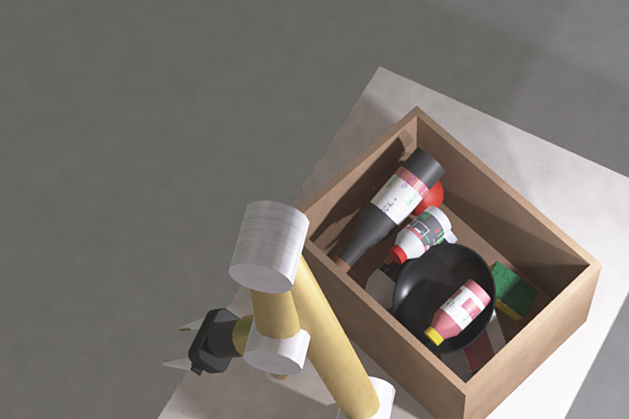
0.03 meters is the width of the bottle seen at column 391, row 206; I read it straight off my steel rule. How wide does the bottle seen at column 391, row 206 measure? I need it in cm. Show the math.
True span = 3.0 cm (your figure)
No estimate is needed, so the answer is 3.0 cm.
